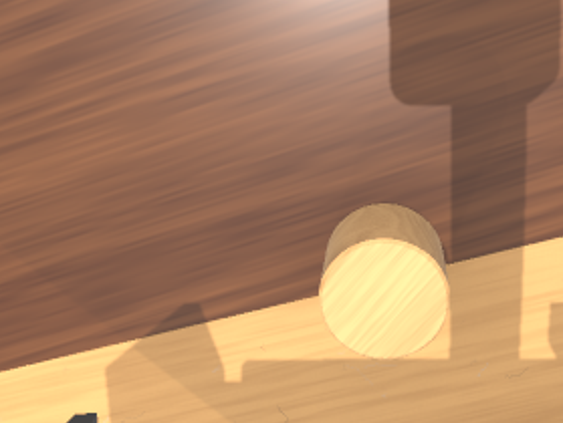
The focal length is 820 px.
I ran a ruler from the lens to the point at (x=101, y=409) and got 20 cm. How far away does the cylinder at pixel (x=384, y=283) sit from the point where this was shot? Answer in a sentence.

The camera is 15.7 cm from the cylinder at pixel (x=384, y=283).

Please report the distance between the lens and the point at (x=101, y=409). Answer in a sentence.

No need to estimate: it's 20 cm.

